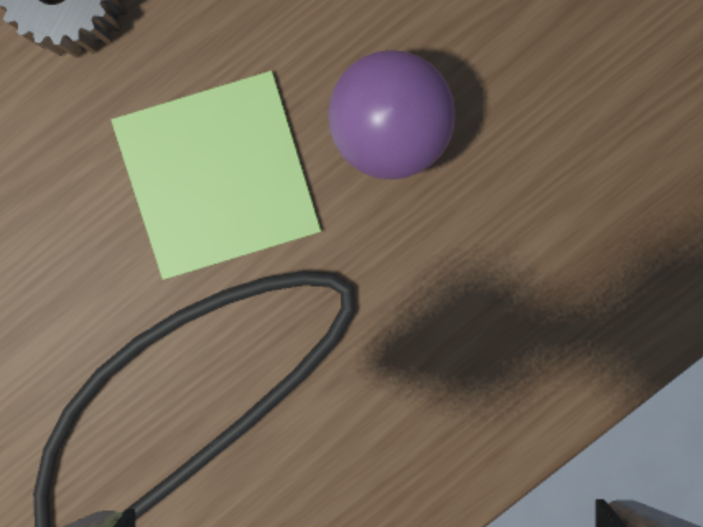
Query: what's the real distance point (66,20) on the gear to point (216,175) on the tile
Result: about 7.1cm
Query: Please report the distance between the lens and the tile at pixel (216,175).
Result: about 27.2cm
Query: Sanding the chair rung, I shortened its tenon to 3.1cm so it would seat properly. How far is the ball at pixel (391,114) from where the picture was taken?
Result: about 23.2cm
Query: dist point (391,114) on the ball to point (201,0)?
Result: about 9.1cm
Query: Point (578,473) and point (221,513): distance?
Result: about 88.7cm
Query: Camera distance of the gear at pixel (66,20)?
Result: about 25.2cm
